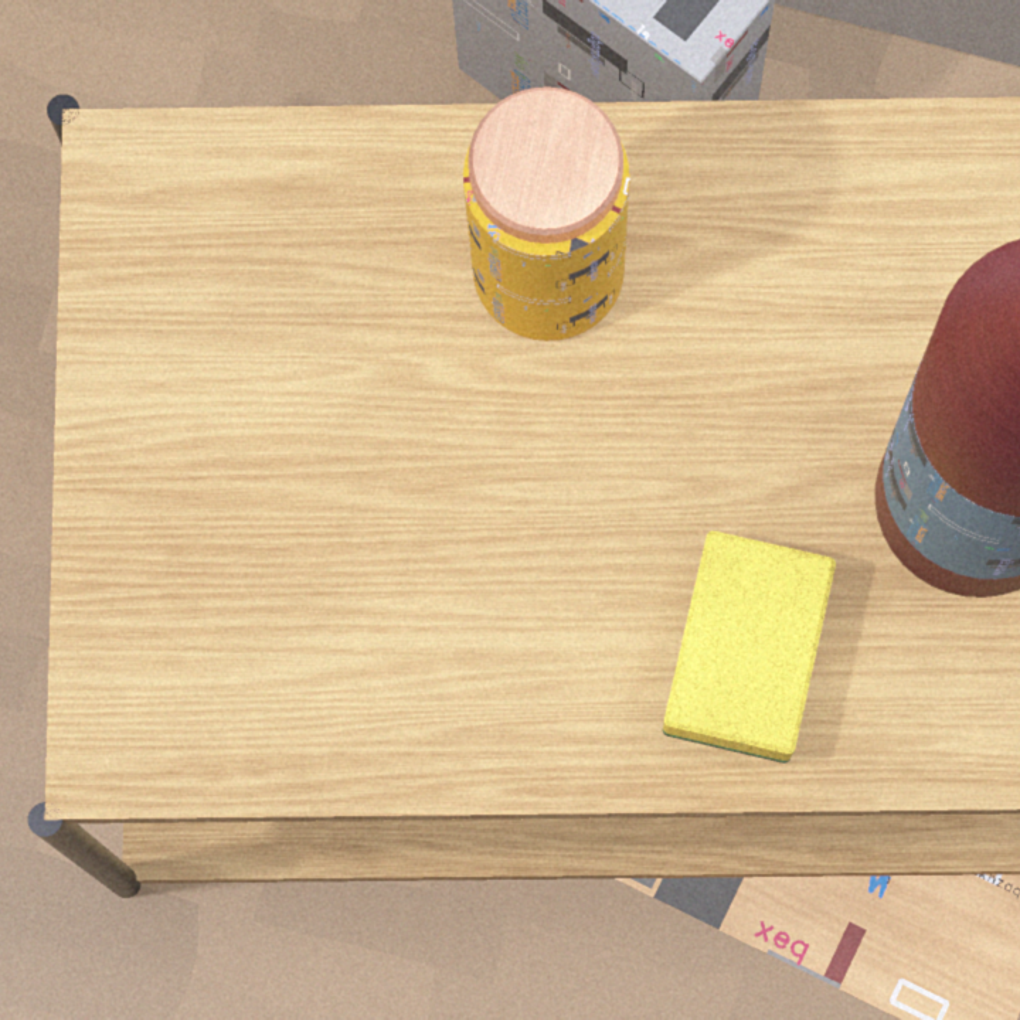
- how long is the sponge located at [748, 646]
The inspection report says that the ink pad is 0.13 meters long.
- Approximately 0.09 meters
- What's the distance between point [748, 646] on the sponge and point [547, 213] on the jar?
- Approximately 0.21 meters
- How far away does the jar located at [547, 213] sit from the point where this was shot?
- Approximately 1.24 meters
